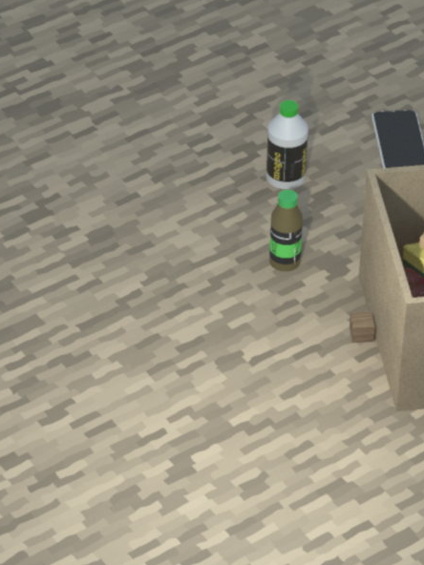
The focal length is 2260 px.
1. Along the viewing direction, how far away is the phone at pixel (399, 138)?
The phone at pixel (399, 138) sits 3.82 metres from the camera.
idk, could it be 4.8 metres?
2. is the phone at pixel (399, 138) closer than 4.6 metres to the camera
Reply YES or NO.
YES
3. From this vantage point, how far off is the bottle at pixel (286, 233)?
The distance between the lens and the bottle at pixel (286, 233) is 3.53 metres.
